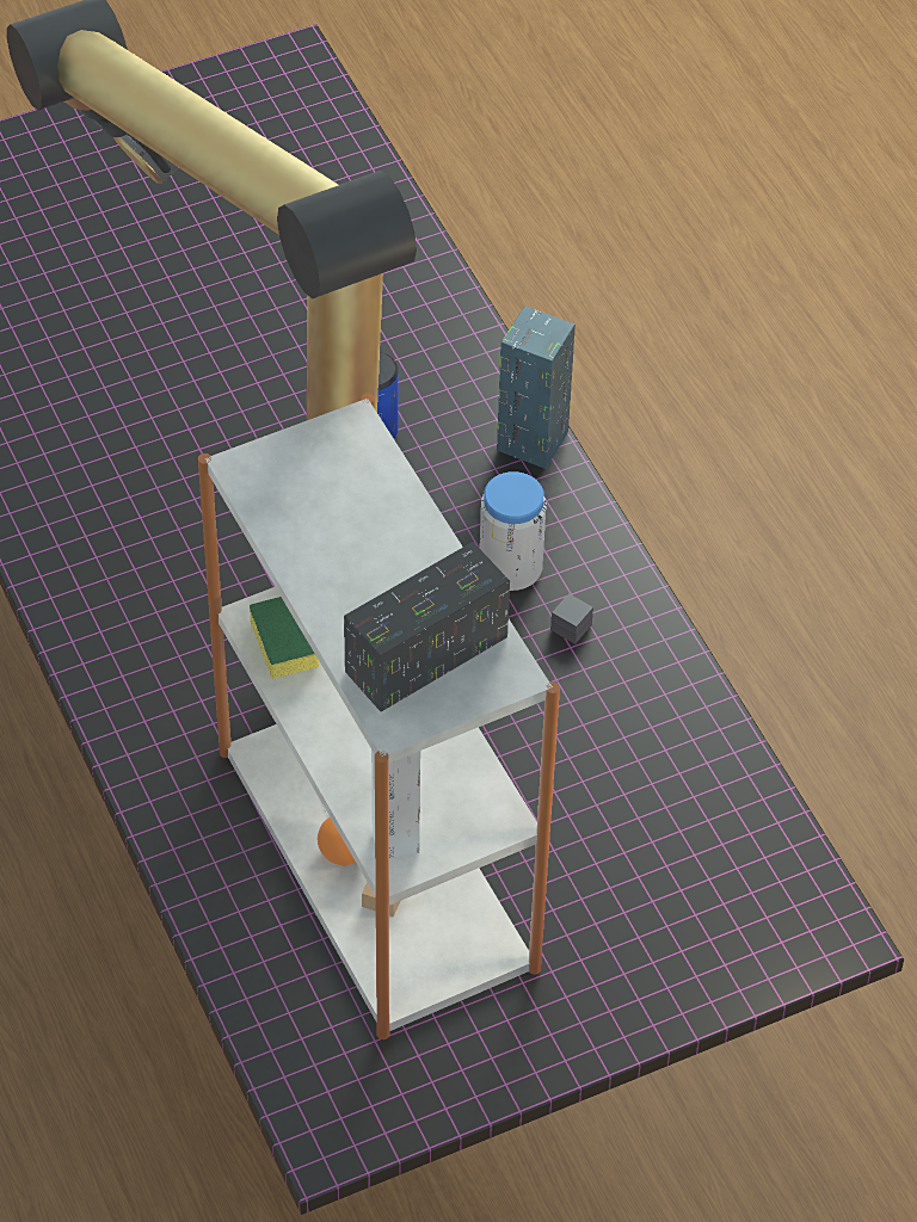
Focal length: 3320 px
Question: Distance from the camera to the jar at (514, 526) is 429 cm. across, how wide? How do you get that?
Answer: Depth = 429.0 cm, as given
Edges: (480, 531), (543, 531)
Size in pixels = 543 − 480 = 63 px
True size = depth × size in pixels / focal length = 429.0 × 63 / 3320 = 8.1 cm
